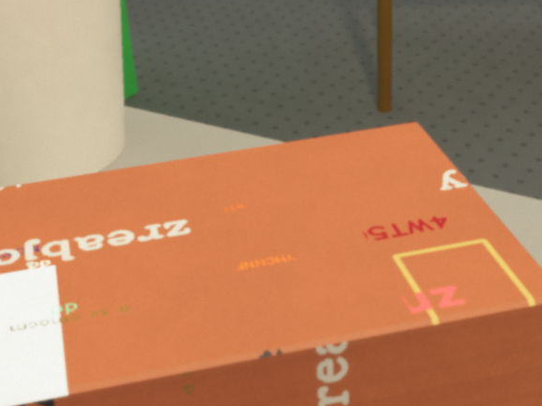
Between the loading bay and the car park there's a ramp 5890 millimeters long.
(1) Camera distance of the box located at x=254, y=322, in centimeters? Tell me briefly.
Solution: 16.4cm.
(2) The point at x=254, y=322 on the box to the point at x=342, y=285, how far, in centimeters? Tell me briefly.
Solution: Around 1.8cm, point to point.
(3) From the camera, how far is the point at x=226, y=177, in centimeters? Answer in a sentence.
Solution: It's 20.8cm away.
